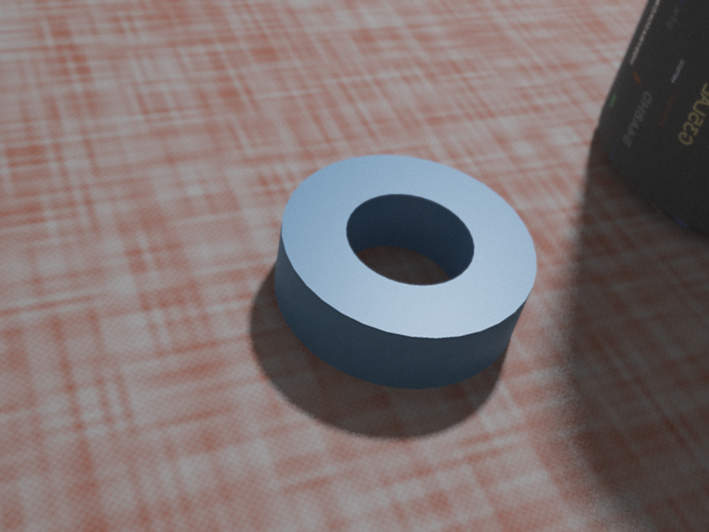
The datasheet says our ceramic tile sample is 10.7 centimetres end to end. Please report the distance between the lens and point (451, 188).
approx. 23.8 centimetres
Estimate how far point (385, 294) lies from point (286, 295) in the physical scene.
approx. 2.5 centimetres
